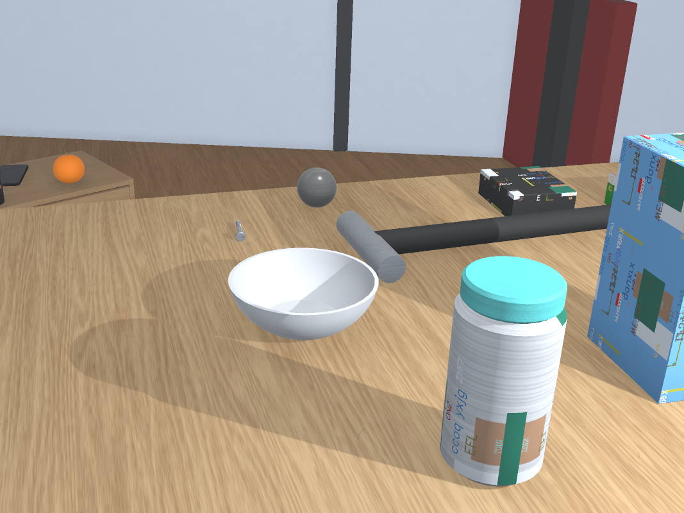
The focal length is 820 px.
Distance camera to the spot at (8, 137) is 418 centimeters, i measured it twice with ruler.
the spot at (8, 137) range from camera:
418 centimeters.
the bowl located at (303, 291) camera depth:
68.8 centimeters.
